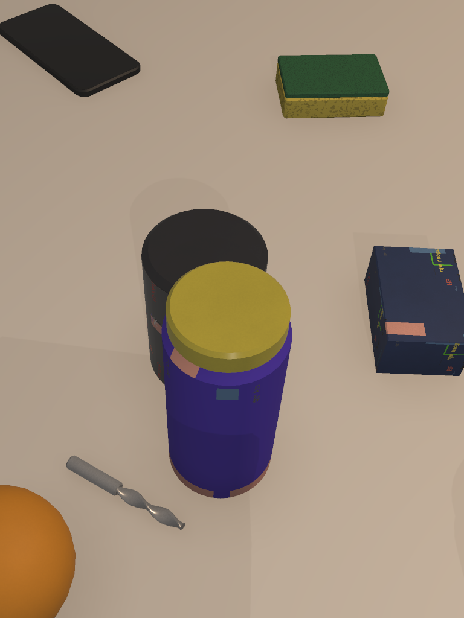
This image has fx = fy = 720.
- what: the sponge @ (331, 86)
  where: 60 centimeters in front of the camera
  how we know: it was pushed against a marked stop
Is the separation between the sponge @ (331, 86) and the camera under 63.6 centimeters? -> Yes
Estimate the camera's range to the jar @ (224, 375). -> 30.1 centimeters
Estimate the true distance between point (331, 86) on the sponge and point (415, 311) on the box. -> 25 centimeters
